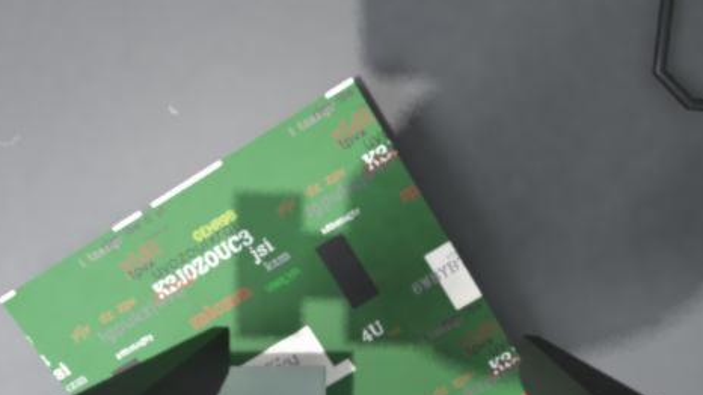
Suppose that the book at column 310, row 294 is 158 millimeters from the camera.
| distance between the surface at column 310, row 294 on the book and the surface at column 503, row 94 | 90 millimeters |
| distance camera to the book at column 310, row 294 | 158 millimeters |
